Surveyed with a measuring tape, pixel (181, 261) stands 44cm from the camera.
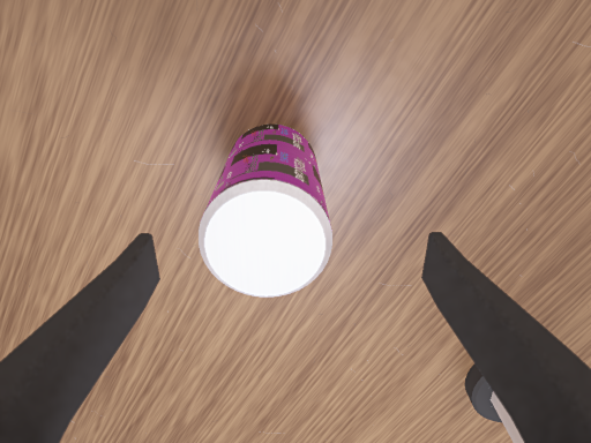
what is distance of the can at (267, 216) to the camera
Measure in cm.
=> 24cm.
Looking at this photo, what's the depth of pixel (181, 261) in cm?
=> 44cm.
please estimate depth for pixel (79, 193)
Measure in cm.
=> 40cm.
